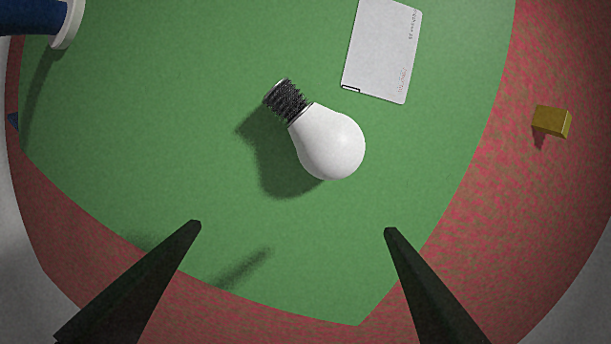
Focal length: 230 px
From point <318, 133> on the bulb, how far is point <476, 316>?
249.8cm
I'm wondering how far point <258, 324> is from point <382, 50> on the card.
189cm
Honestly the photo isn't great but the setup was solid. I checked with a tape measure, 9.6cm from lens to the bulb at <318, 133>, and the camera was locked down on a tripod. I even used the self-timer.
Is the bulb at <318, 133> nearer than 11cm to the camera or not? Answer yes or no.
yes
